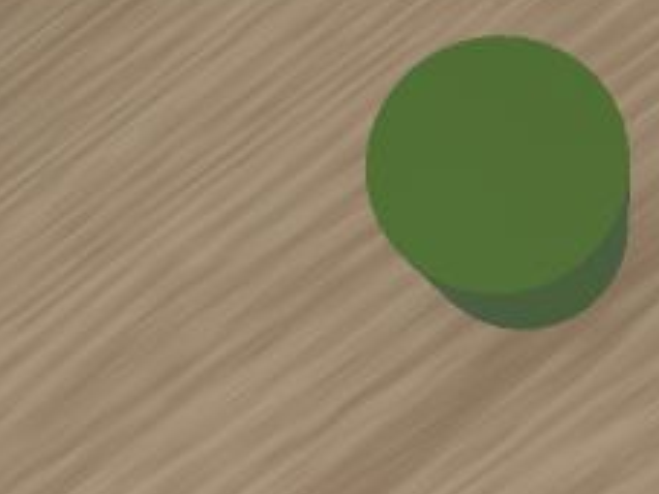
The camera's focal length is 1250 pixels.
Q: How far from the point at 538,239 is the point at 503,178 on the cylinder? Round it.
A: 1cm.
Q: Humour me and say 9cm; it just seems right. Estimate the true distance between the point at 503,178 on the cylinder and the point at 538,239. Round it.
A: 1cm.
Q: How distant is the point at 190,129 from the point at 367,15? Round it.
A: 4cm.
